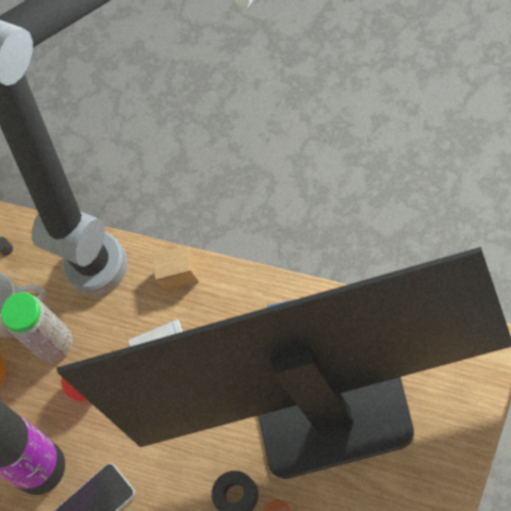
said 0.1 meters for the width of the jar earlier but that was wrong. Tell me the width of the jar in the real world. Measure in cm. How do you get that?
Depth ≈ 250.6 cm
Opposite edges: (21, 341), (51, 312)
Size in pixels = √((51 - 21)² + (341 - 312)²) = 42 px
Focal length ≈ 1650 px
Physical size = depth · size in pixels / focal length = 250.6 · 42 / 1650 = 6.4 cm
